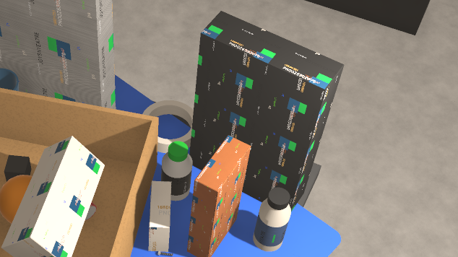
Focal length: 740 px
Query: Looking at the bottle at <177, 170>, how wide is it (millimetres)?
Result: 45mm.
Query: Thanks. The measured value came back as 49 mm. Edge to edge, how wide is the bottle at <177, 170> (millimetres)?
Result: 49mm.
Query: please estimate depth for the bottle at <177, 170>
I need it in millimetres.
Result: 1217mm.
